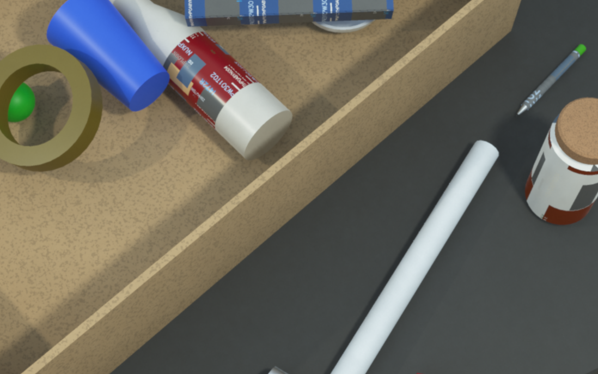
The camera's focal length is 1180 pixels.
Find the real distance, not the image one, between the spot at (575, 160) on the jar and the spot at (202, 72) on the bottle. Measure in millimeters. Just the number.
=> 341
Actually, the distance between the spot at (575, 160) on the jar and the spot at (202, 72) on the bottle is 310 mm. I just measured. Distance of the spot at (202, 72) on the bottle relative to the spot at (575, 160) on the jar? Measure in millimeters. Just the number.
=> 310
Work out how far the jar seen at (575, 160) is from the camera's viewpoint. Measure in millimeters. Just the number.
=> 883
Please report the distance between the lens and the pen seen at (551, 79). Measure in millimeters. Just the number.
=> 1035
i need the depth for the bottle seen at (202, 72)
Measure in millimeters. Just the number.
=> 974
